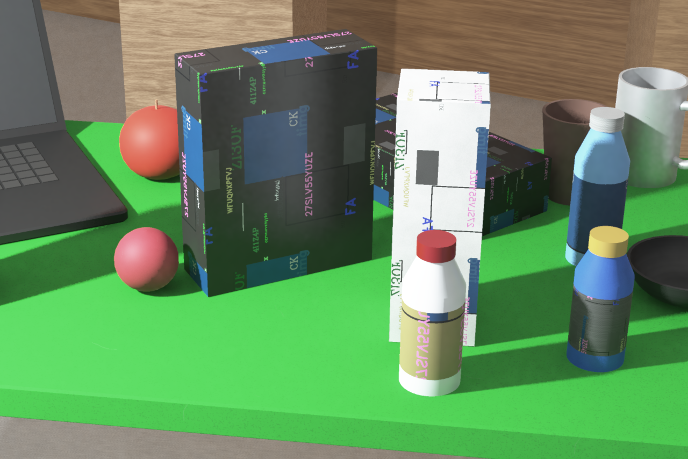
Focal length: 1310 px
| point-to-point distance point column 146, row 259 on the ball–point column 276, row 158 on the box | 142 millimetres |
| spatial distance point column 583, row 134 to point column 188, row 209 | 406 millimetres |
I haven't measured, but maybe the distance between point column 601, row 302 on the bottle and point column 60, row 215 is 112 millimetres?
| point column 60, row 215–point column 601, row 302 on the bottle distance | 543 millimetres |
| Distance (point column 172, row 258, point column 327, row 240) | 144 millimetres |
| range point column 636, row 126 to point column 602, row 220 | 204 millimetres |
